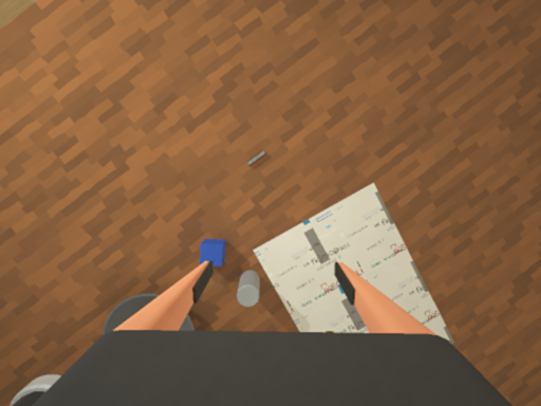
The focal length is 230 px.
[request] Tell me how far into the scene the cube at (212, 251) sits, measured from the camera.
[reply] The cube at (212, 251) sits about 31.5 cm away.
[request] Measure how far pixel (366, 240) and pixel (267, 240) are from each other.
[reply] My estimate is 15.2 cm.
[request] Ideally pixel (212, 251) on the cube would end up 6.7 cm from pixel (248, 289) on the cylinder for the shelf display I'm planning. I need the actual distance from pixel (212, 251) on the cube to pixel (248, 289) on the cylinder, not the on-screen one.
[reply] The distance is about 7.1 cm.
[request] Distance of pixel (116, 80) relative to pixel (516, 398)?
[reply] Roughly 80.8 cm.
